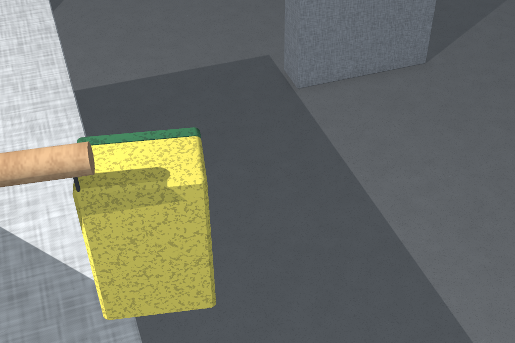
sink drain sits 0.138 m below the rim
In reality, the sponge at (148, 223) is 0.056 m wide.
